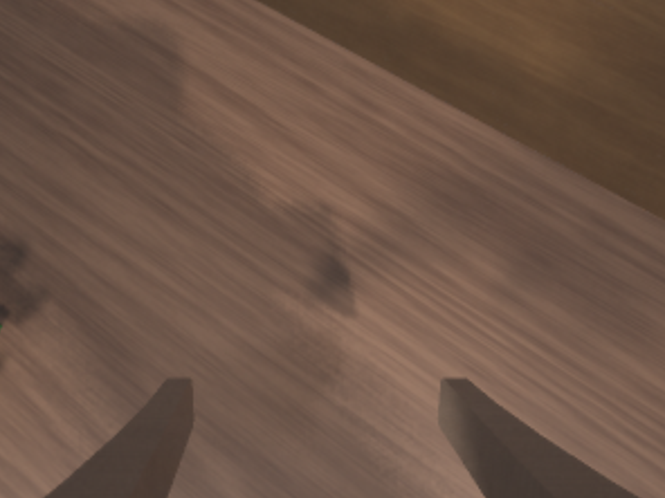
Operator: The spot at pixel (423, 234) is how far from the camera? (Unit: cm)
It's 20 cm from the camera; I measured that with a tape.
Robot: 20
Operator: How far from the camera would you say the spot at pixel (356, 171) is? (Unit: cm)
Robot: 20.9
